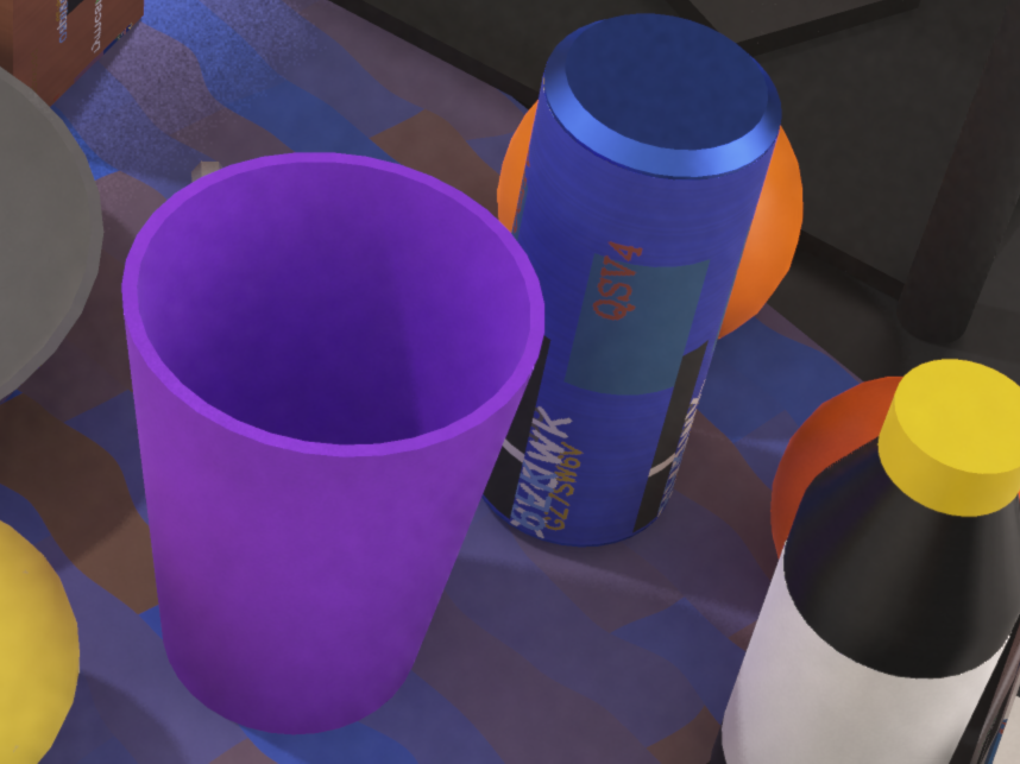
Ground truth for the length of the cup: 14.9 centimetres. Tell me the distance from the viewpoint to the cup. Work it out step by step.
Actual size = 14.9 cm, as given
Edges: (315, 152), (381, 706)
Size in the image = √((381 − 315)² + (706 − 152)²) = 558 px
Focal length ≈ 2470 px
Depth = focal length × actual size / size in the image = 2470 × 14.9 / 558 = 66.0 cm
